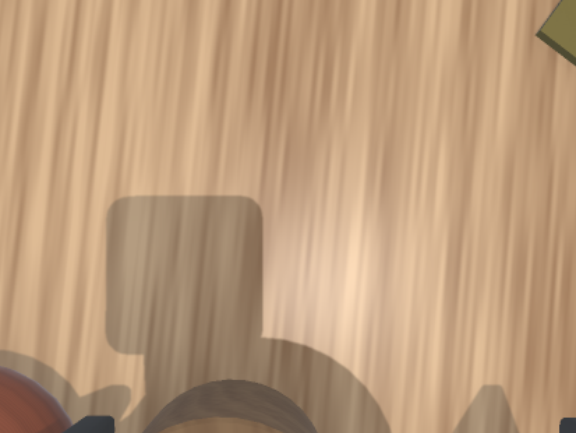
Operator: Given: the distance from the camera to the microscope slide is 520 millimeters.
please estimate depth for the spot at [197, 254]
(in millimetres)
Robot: Looks like 186 millimeters.
